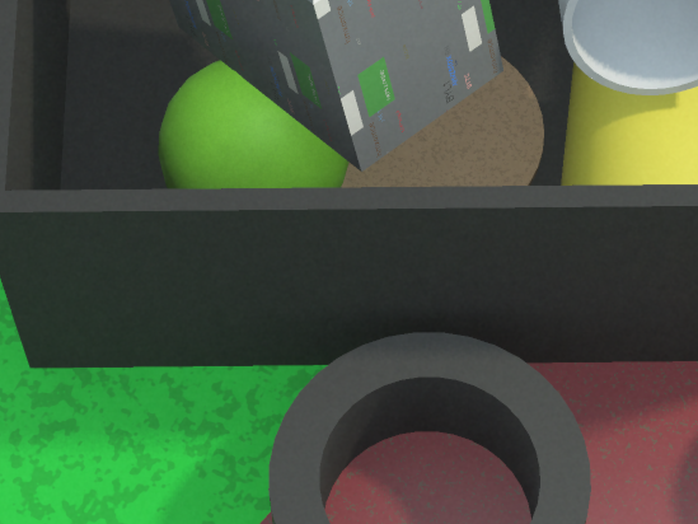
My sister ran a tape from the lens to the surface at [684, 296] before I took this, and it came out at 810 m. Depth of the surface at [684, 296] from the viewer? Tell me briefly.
It looks closer to 807 millimetres, so I'd double-check that 810 m.
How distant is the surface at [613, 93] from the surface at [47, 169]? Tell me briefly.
approx 211 millimetres
